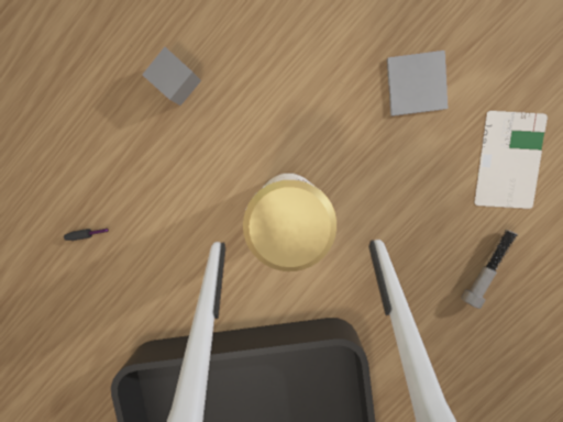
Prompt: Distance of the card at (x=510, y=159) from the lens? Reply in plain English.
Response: Measured from the camera, the card at (x=510, y=159) is 31.1 centimetres away.

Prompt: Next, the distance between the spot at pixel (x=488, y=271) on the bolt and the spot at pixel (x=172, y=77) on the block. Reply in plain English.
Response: Between the spot at pixel (x=488, y=271) on the bolt and the spot at pixel (x=172, y=77) on the block, the distance is 32.8 centimetres.

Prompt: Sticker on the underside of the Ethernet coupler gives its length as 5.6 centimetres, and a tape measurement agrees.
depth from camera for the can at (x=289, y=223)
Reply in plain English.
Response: Measured from the camera, the can at (x=289, y=223) is 18.7 centimetres away.

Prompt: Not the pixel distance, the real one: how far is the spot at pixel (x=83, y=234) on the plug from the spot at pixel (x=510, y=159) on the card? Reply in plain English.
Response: A straight line from the spot at pixel (x=83, y=234) on the plug to the spot at pixel (x=510, y=159) on the card would be 40.3 centimetres long.

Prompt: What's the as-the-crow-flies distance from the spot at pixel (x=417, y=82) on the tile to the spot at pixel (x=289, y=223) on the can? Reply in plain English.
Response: A string stretched from the spot at pixel (x=417, y=82) on the tile to the spot at pixel (x=289, y=223) on the can would measure 20.2 centimetres.

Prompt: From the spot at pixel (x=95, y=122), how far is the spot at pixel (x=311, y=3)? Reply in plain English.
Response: A straight line from the spot at pixel (x=95, y=122) to the spot at pixel (x=311, y=3) would be 22.3 centimetres long.

